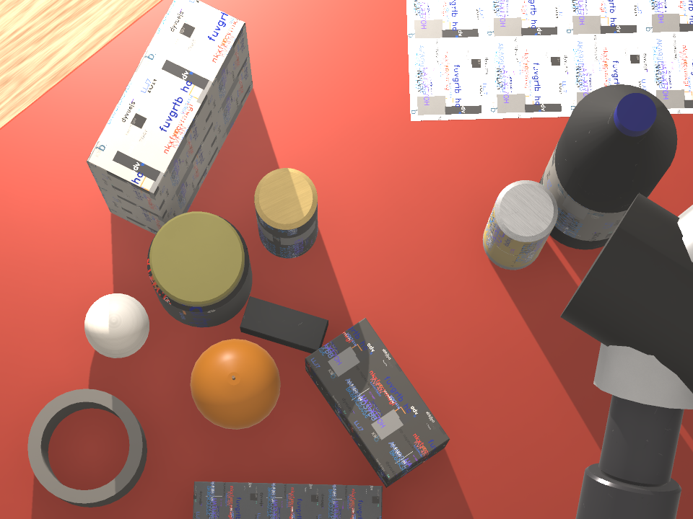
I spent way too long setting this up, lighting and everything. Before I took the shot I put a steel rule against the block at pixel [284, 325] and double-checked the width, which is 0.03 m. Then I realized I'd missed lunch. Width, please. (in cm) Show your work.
Real size ≈ 3.0 cm (as stated)
There's nothing to calculate: the width is 3.0 cm.
